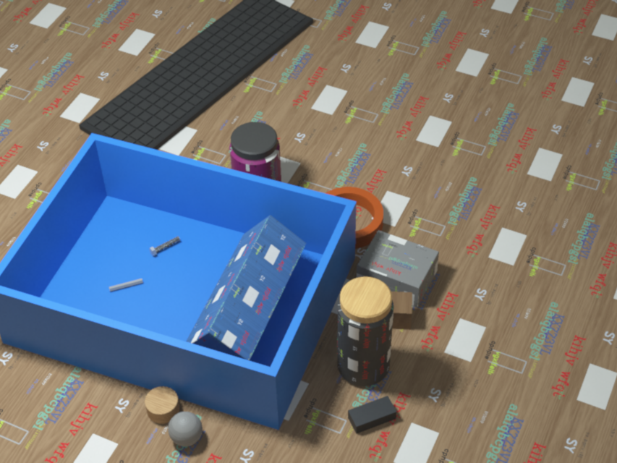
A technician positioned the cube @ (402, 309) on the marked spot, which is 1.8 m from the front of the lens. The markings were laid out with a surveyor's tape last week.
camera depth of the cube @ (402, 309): 1.8 m
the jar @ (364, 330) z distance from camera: 1.6 m
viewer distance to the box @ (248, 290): 1.8 m
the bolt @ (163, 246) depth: 1.9 m
